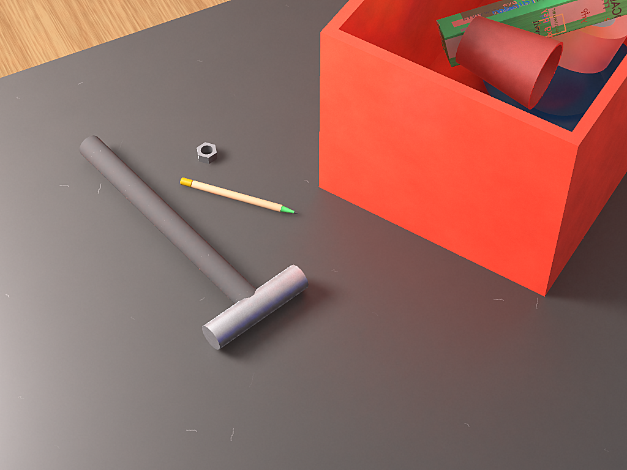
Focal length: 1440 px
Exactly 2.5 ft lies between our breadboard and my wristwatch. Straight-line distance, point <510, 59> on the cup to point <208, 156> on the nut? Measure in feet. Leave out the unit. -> 1.1
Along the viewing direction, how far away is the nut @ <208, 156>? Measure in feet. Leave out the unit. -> 4.9
